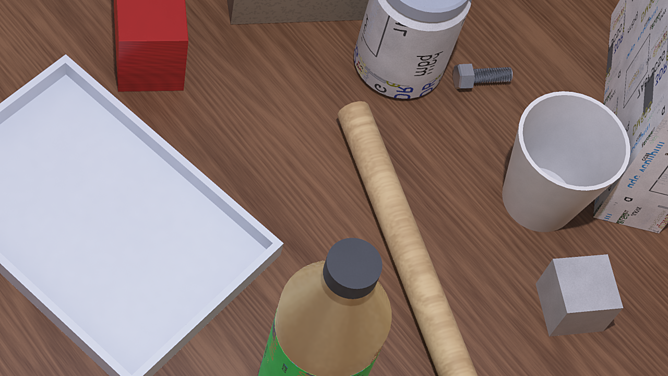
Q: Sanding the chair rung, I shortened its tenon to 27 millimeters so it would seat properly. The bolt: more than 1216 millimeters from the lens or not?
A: no
